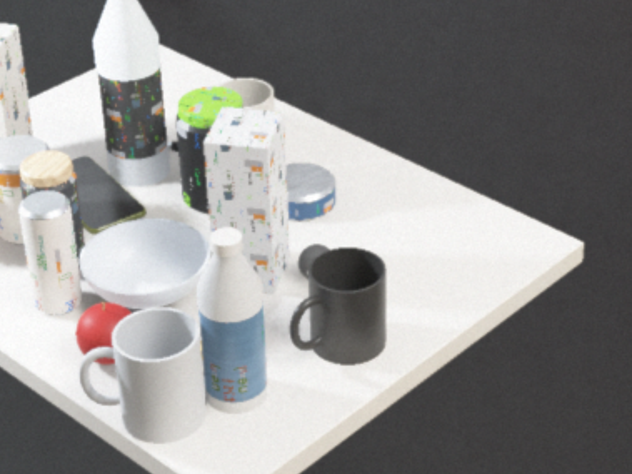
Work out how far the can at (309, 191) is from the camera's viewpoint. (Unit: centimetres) 183cm
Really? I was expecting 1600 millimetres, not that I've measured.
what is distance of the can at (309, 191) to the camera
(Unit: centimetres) 183cm
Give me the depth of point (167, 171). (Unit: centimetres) 193cm
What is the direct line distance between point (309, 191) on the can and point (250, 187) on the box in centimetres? 19cm
